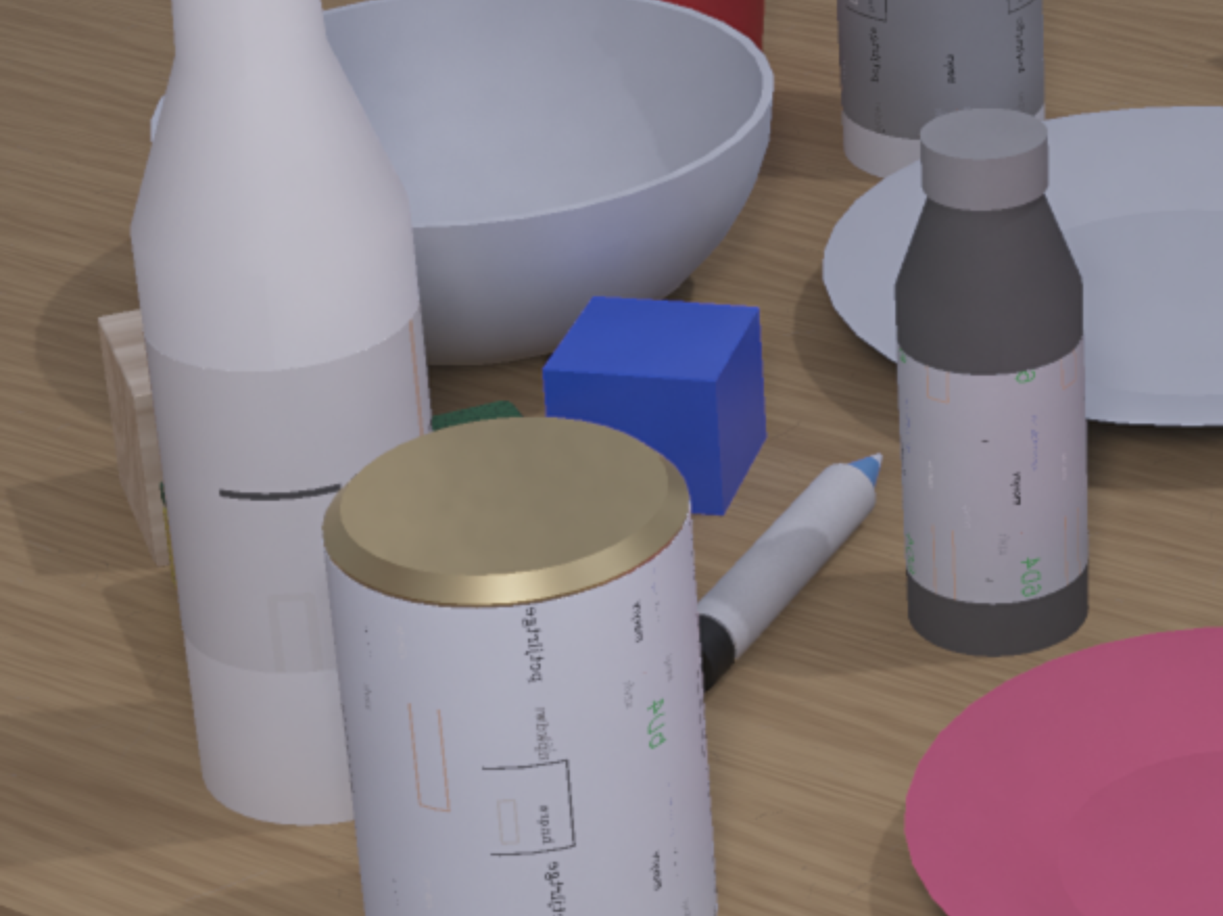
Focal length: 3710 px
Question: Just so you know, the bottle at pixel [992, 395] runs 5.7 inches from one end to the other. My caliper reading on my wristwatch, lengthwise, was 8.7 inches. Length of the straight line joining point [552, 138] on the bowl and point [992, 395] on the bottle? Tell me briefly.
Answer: 12.9 inches

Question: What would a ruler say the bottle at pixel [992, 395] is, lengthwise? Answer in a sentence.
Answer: It's 5.7 inches long.

